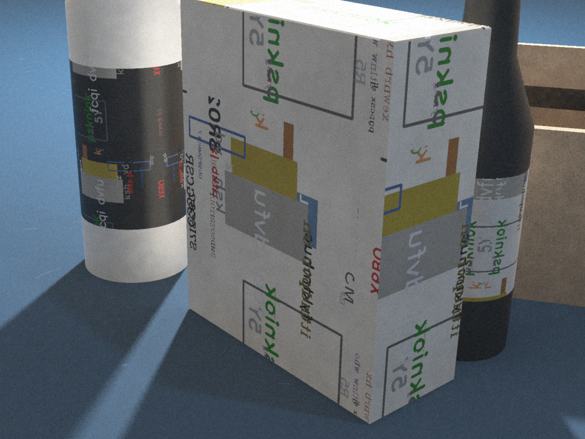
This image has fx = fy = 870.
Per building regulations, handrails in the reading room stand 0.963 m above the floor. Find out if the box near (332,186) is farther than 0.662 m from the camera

Nope.

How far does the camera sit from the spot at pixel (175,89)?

0.572 m.

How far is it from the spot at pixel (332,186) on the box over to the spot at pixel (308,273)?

0.056 m.

